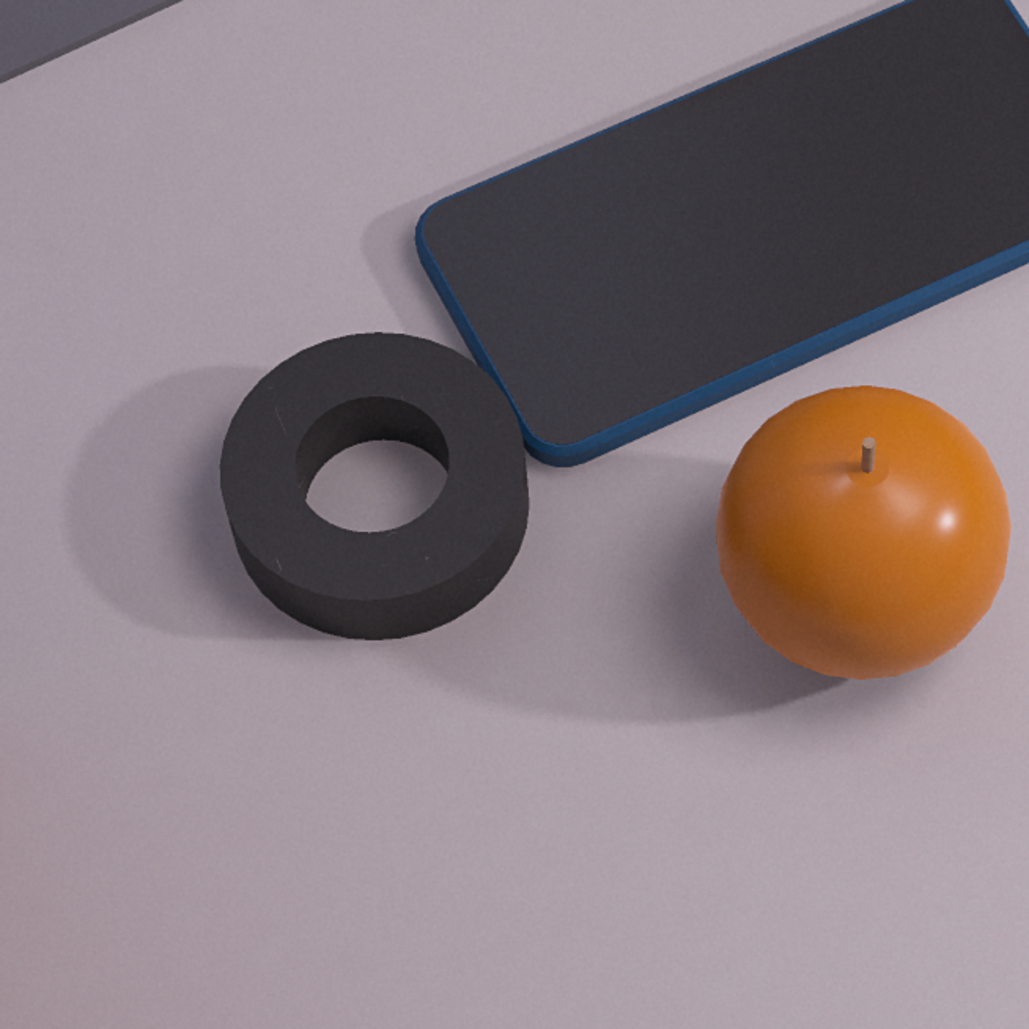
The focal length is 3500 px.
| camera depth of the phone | 76.5 centimetres. |
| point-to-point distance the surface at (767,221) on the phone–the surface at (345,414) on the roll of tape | 10.3 centimetres. |
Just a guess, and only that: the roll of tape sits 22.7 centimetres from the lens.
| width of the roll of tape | 6.2 centimetres. |
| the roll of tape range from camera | 73.6 centimetres. |
